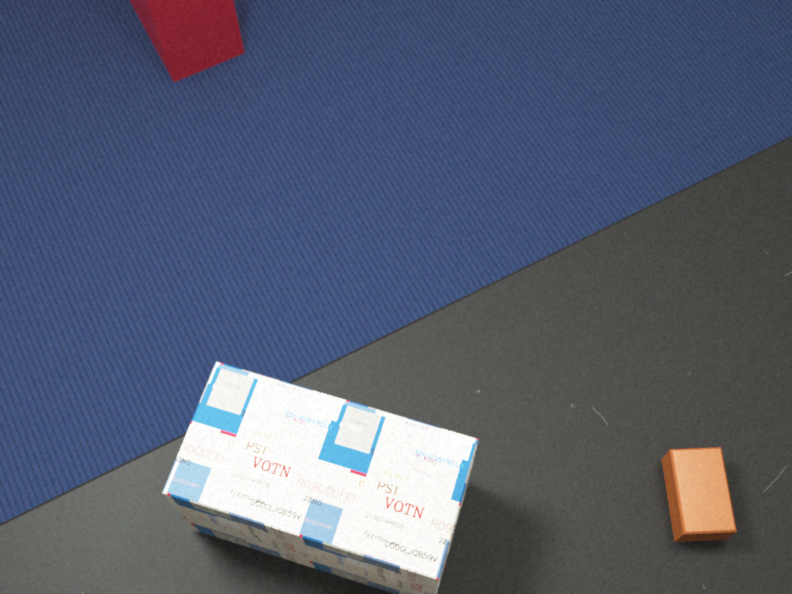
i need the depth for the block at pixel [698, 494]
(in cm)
50.3
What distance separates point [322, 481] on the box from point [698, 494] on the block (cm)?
19
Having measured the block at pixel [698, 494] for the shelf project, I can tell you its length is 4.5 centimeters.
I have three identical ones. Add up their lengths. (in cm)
13.5
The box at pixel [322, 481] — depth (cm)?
45.1
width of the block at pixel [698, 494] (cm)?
3
